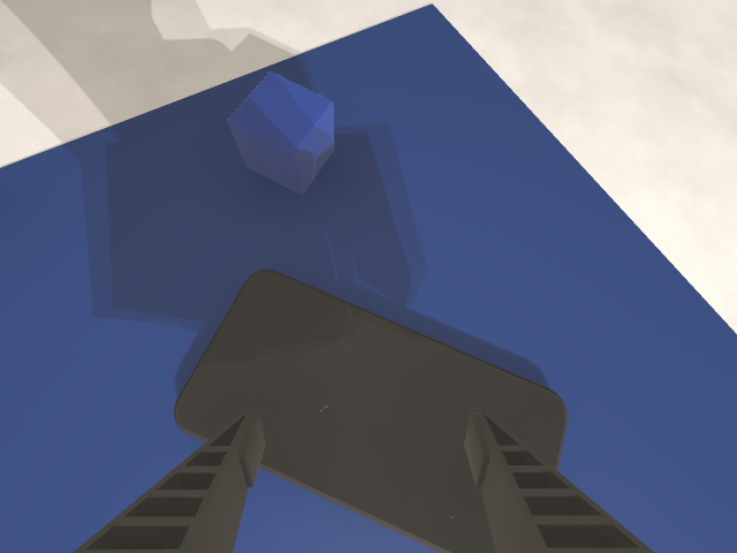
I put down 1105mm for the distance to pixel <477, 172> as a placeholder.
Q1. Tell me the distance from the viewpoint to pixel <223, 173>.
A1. The depth is 175mm.

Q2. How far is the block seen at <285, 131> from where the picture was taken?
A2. Its depth is about 147mm.

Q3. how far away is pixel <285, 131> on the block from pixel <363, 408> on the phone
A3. Just about 119mm.

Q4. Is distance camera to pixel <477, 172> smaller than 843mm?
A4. yes

